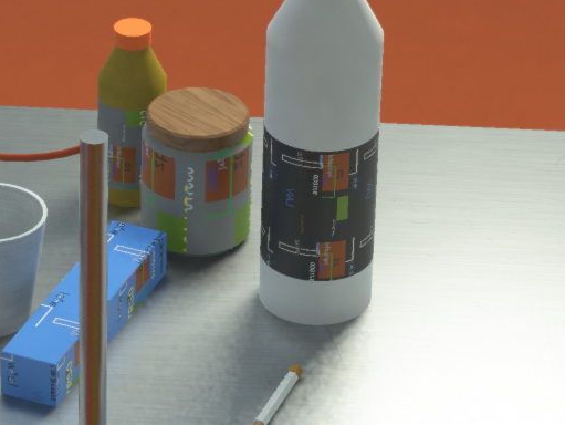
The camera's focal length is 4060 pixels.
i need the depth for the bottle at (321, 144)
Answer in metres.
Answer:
3.05 m
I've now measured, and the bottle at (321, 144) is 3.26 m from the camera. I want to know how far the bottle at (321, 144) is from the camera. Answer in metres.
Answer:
3.26 m
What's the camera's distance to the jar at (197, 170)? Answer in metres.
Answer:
3.38 m
